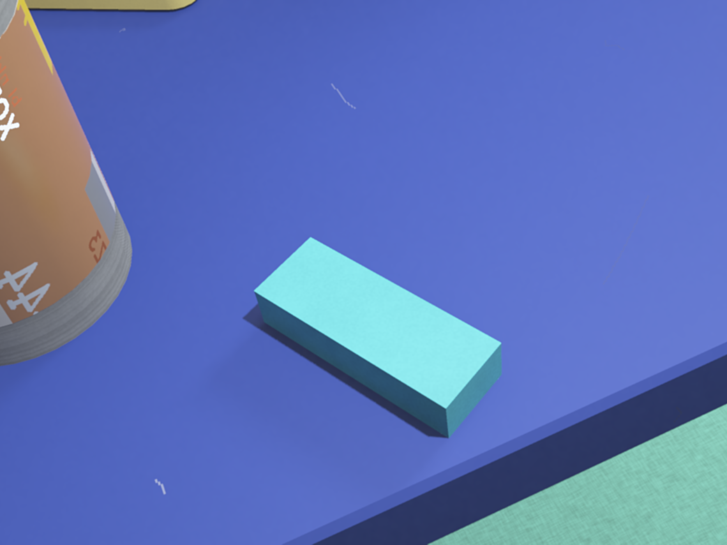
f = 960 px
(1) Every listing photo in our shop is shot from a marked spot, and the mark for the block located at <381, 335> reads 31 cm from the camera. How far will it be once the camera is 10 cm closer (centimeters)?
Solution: 21 cm
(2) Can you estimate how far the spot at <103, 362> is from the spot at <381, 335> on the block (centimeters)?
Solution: 10.2 cm
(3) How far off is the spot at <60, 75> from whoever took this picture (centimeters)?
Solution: 45 cm
